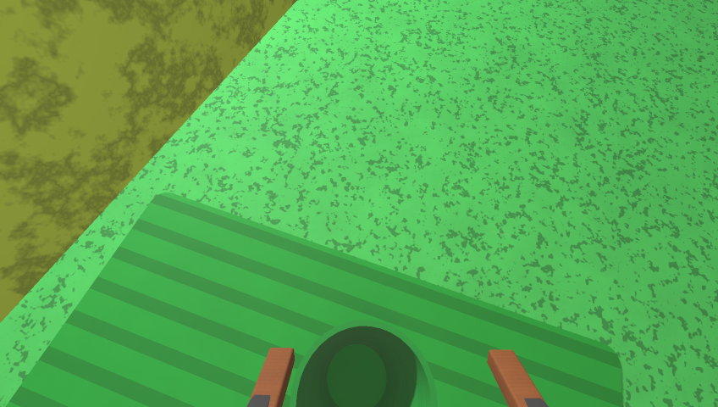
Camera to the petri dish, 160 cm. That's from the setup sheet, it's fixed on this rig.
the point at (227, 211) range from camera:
26.8 cm
